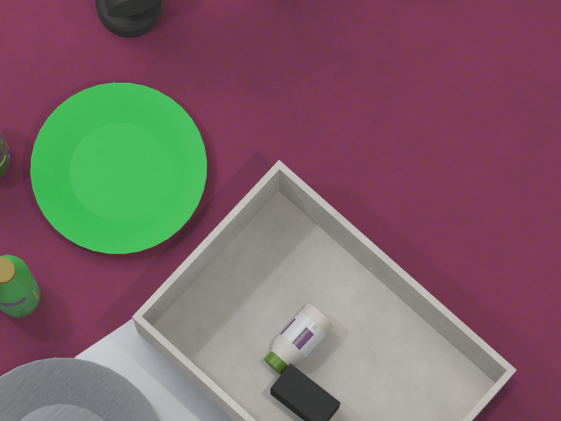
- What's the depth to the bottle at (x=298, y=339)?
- Roughly 2.58 metres
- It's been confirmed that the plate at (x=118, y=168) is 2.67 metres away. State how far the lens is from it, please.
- 2.67 metres
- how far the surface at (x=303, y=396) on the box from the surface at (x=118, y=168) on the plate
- Roughly 0.38 metres
